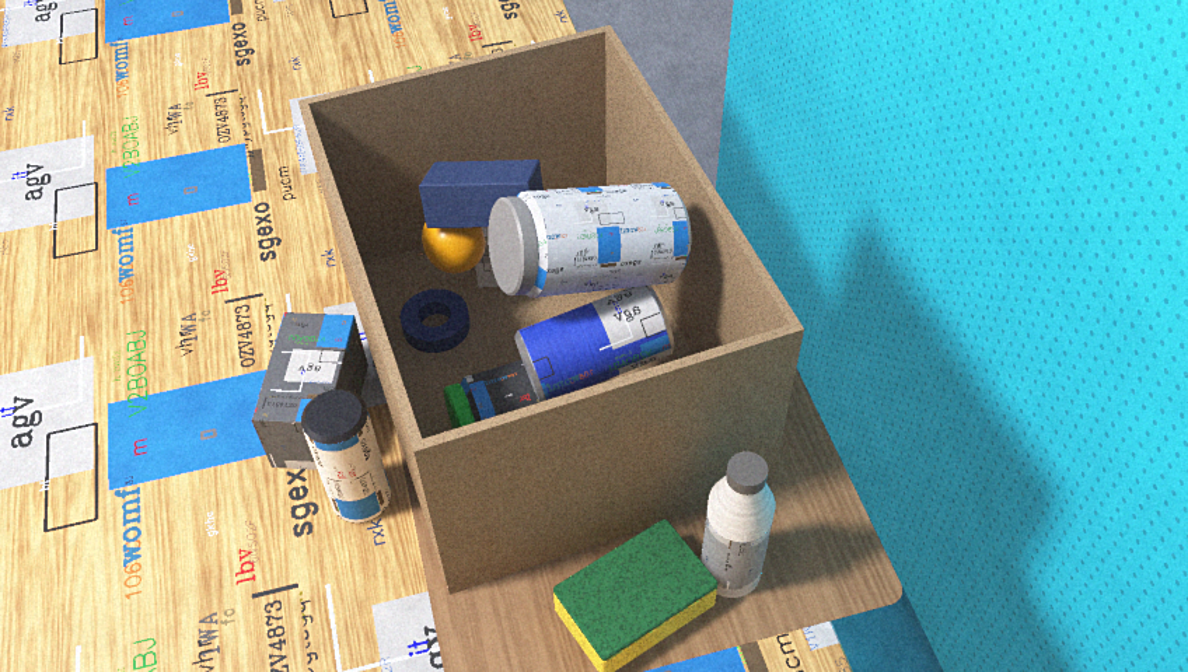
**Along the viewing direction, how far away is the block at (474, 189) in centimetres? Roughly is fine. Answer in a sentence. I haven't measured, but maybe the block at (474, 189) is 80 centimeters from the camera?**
It's roughly 101 centimeters from the lens.

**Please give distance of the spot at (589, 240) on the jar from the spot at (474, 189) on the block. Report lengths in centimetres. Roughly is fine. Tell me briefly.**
Somewhere around 17 centimeters.

